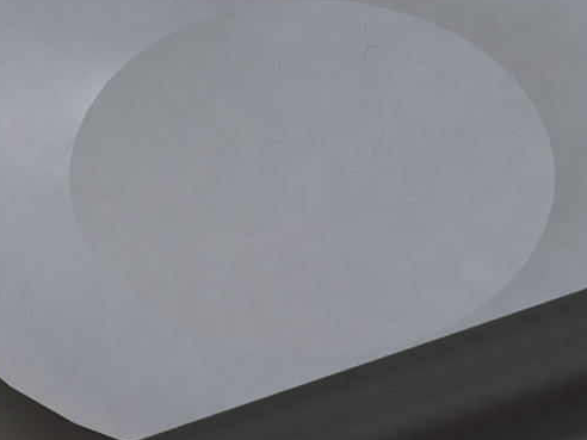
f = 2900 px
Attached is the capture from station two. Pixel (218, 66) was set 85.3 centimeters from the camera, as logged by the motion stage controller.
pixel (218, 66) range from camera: 85.3 centimeters
